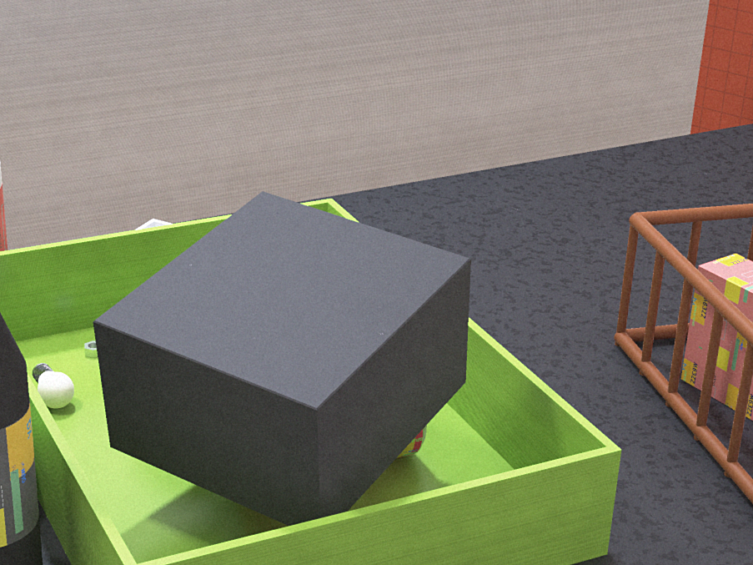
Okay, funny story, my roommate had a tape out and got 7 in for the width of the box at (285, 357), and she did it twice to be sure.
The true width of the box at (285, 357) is 7 in.
